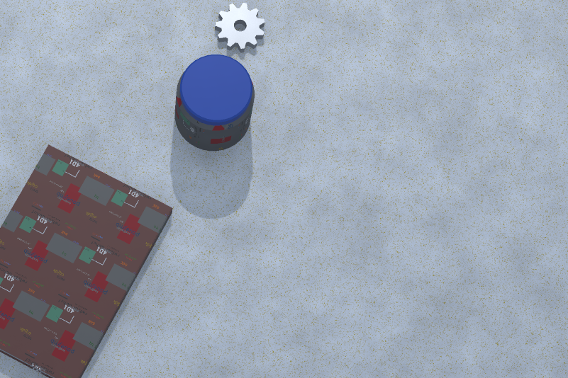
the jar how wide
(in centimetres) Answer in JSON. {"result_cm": 9}
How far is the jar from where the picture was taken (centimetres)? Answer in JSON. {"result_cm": 227}
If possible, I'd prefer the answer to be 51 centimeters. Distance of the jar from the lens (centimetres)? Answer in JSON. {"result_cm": 227}
